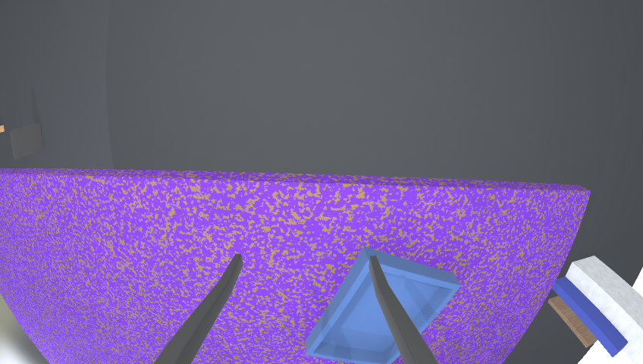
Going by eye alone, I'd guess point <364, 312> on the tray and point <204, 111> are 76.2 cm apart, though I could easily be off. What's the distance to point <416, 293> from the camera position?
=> 27.7 cm
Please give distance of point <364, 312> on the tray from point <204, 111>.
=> 90.1 cm
